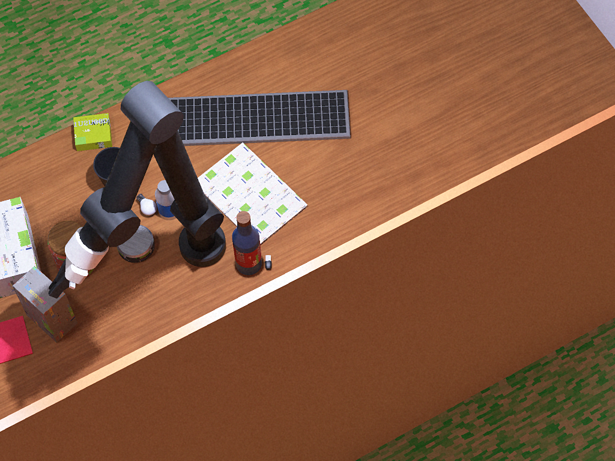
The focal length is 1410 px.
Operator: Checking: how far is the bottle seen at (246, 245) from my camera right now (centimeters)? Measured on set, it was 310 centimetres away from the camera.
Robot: 310 centimetres
